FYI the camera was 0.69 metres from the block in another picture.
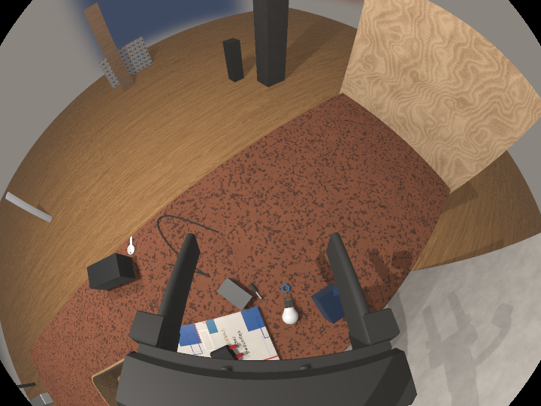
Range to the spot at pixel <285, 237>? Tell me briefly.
Roughly 0.4 metres.
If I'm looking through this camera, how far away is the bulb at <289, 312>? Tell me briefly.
Roughly 0.32 metres.
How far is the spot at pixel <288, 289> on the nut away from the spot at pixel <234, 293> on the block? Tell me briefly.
Straight line: 0.1 metres.
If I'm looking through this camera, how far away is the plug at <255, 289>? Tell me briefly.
Somewhere near 0.35 metres.
